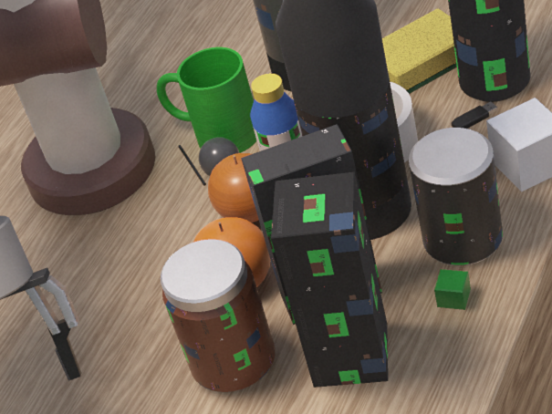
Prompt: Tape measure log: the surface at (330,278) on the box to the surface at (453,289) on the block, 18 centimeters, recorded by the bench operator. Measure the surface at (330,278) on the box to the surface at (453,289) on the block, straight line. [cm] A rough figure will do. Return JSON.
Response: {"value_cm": 18}

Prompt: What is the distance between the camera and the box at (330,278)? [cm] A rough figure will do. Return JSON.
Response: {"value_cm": 117}

